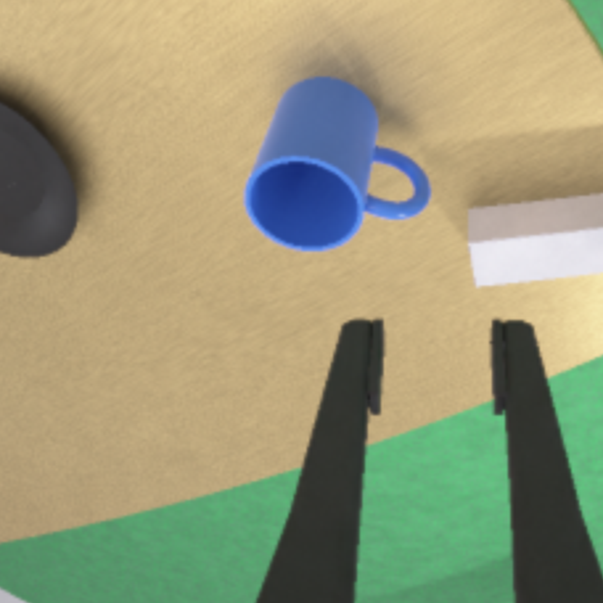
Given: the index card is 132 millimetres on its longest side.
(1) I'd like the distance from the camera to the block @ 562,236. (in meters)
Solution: 0.416 metres.
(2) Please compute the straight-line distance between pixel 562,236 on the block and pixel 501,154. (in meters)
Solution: 0.065 metres.
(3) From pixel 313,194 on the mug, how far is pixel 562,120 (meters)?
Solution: 0.16 metres.
